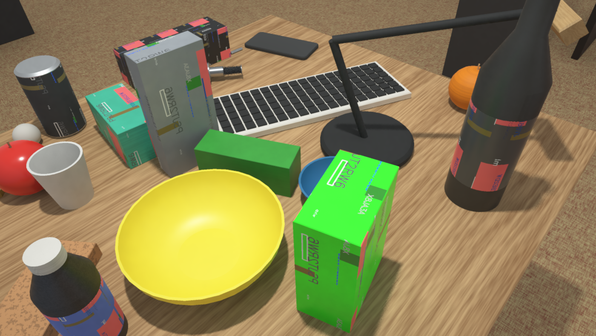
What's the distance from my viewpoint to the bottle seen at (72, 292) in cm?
36.2 cm
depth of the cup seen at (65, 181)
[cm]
54.2 cm
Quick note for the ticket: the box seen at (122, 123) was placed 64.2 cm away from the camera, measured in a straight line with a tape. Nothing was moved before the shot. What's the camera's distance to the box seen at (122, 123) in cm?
64.2 cm
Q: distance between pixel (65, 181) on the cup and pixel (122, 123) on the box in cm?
12.4 cm
